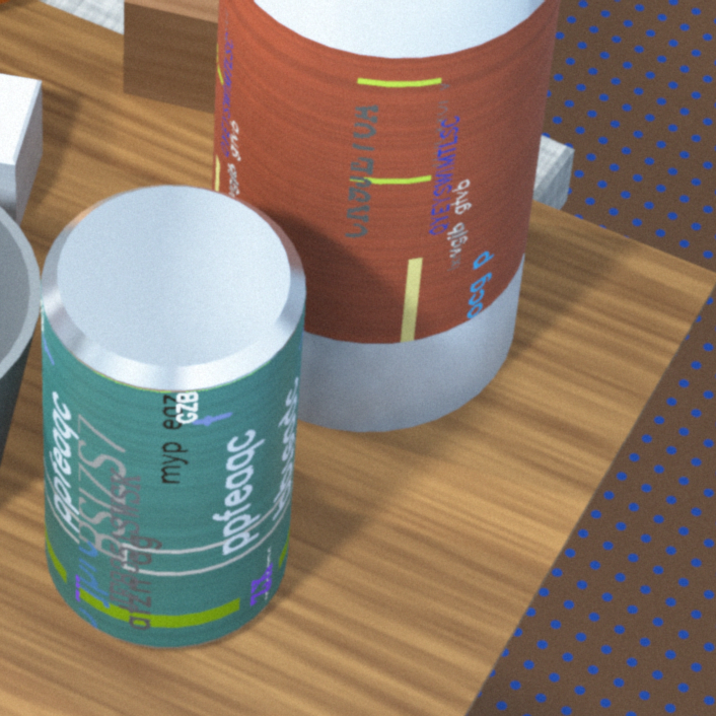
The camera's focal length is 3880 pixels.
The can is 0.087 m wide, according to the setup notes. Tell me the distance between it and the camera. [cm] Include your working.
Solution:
Physical span = 8.7 cm (from the question)
Endpoints: (43, 416), (296, 416)
Span in pixels = 296 - 43 = 253 px
Distance = focal length * physical span / span in pixels = 3880 * 8.7 / 253 = 133.4 cm
